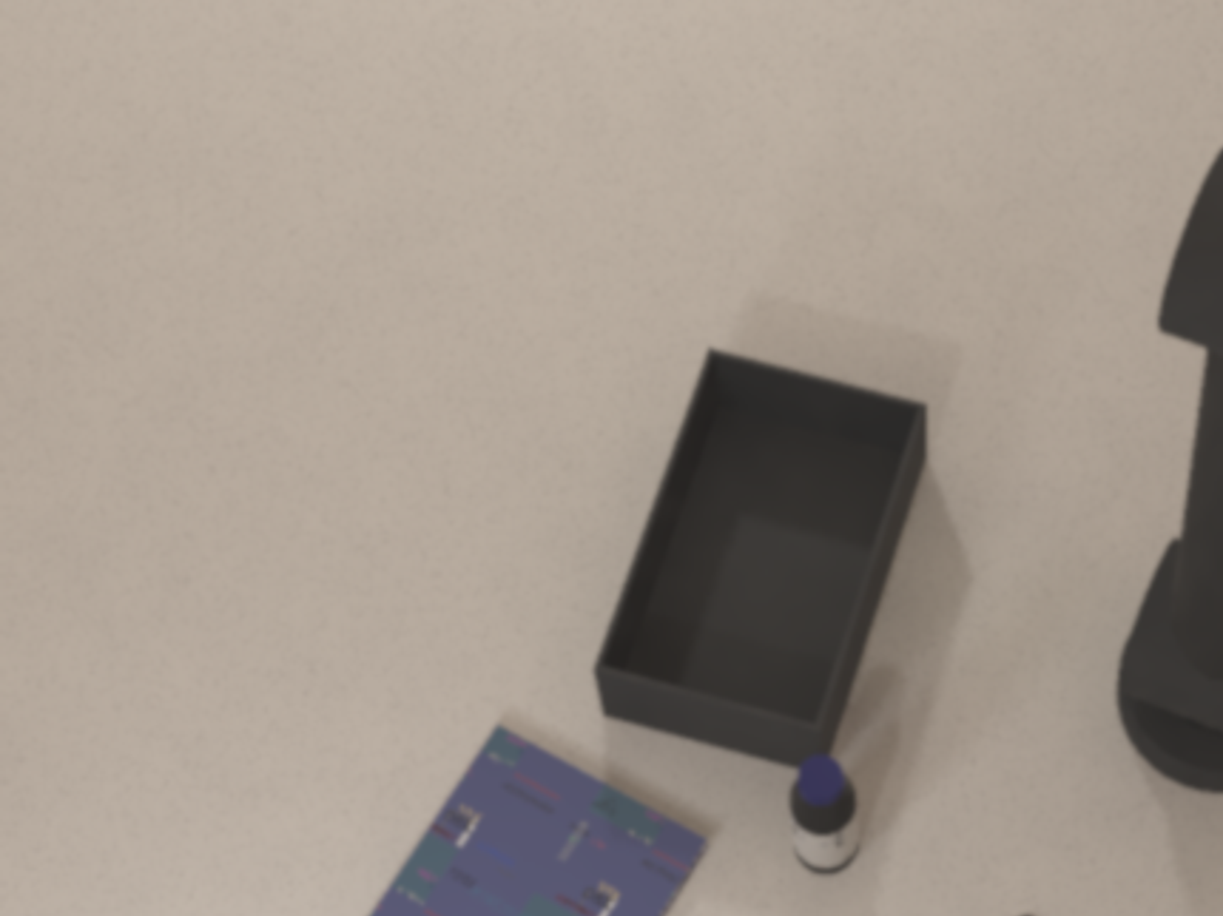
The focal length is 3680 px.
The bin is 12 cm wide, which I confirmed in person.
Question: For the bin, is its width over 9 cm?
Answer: yes

